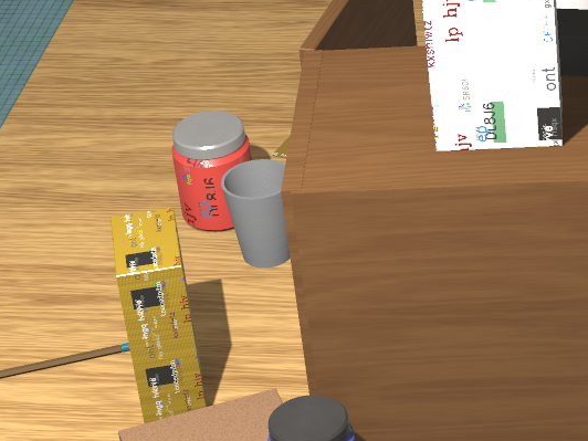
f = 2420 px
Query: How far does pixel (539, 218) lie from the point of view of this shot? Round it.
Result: approx. 1.8 meters
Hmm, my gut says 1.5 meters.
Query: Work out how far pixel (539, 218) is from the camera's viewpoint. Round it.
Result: approx. 1.8 meters
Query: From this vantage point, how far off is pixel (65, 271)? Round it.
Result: approx. 2.3 meters
